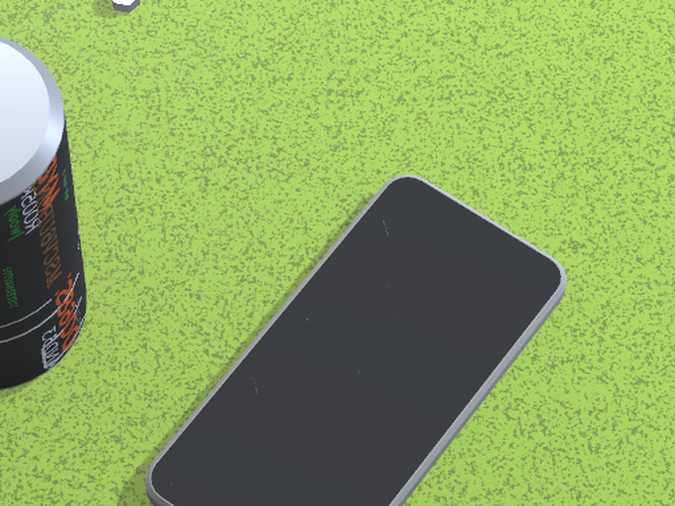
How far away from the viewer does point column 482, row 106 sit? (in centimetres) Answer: 98
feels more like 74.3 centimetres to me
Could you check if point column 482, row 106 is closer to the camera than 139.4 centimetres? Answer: yes
